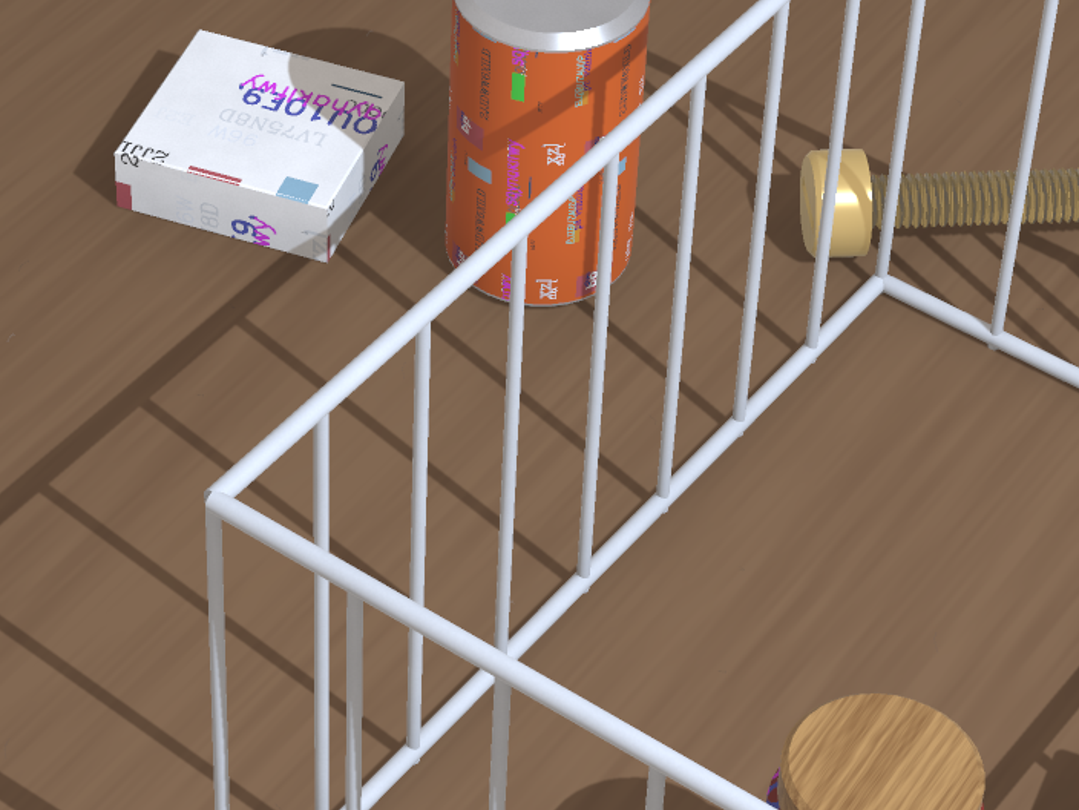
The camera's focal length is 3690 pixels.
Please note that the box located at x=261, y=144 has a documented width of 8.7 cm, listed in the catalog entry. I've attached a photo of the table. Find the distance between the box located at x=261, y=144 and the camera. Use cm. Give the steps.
Physical span: about 8.7 cm, as given
Opposite edges: (143, 112), (378, 176)
Span in the image = sqrt((378 - 143)^2 + (176 - 112)^2) = 244 px
Depth = focal length * physical span / span in the image = 3690 * 8.7 / 244 = 131.6 cm
